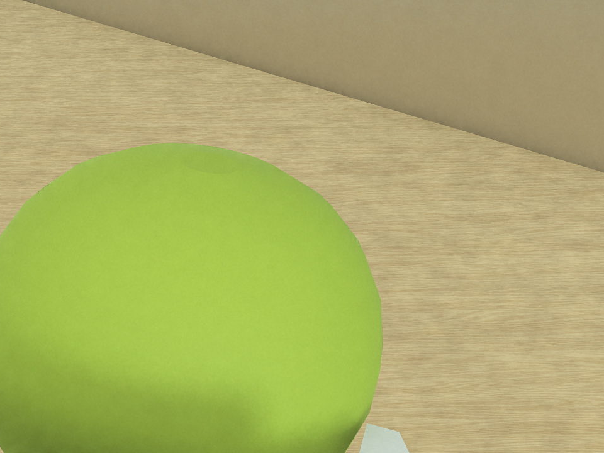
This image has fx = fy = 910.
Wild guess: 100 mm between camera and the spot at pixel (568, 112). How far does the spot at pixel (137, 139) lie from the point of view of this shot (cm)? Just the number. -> 246.2
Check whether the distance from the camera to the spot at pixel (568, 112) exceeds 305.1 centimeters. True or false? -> false
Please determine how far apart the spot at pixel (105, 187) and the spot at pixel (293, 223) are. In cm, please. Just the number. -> 3.3
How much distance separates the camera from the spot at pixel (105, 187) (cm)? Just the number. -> 16
